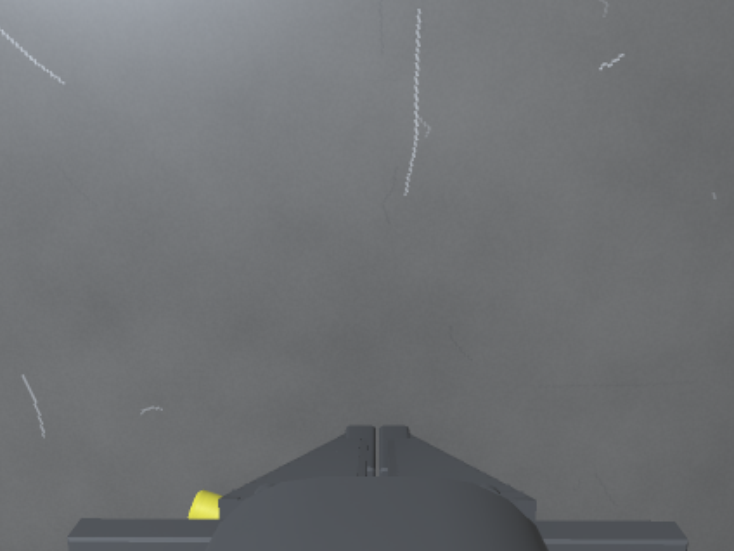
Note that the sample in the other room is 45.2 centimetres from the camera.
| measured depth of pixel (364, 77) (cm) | 14.2 |
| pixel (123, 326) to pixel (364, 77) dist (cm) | 8.1 |
